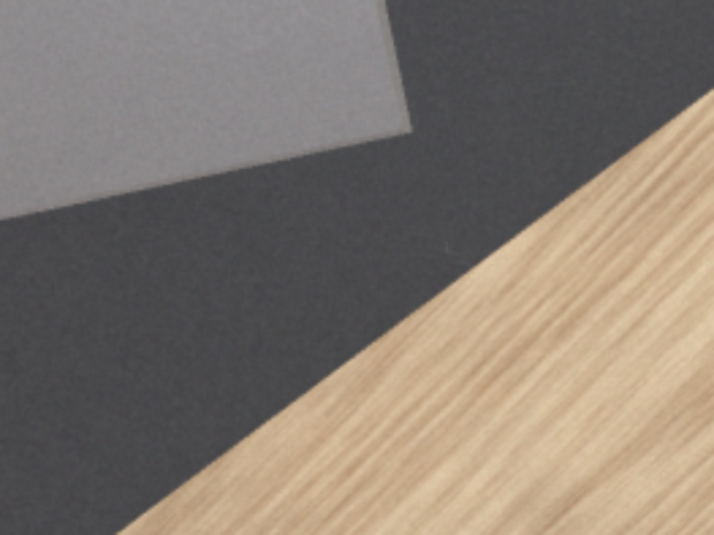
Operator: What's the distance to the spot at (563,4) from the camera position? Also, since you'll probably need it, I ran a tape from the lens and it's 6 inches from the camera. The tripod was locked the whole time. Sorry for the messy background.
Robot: 6 inches.
